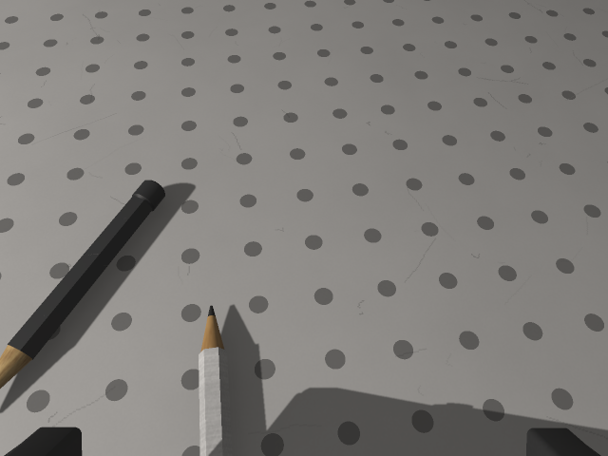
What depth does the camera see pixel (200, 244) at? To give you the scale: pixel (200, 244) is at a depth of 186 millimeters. 186 millimeters, going by the figure you gave.
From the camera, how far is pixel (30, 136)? 217 millimeters from the camera.
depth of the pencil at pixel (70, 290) That's 164 millimeters.
